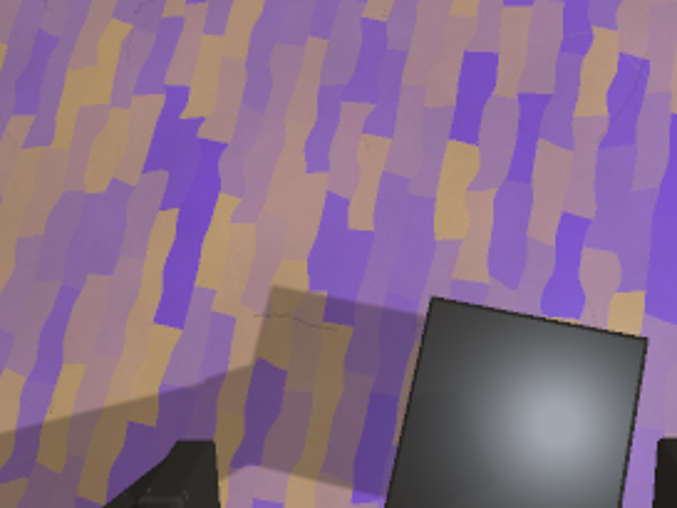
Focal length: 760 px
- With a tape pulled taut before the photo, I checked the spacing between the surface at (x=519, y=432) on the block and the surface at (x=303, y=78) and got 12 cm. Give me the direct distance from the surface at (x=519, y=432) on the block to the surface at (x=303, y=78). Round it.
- 12 cm
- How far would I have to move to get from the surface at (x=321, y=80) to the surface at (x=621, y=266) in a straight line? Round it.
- 10 cm
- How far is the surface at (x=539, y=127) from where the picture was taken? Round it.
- 19 cm
